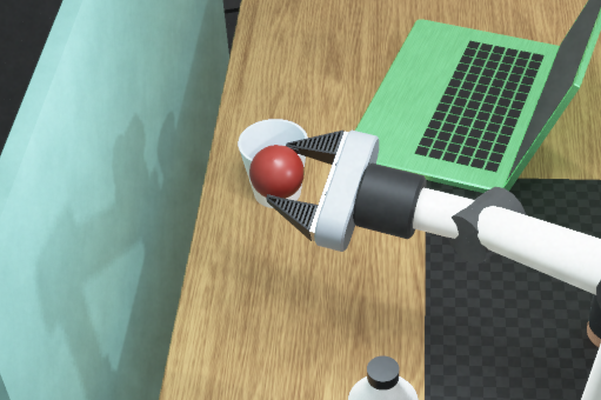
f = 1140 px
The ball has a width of 5.5 cm.
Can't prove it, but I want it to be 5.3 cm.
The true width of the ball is 5.5 cm.
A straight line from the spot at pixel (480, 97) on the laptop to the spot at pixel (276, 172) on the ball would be 51.2 cm long.
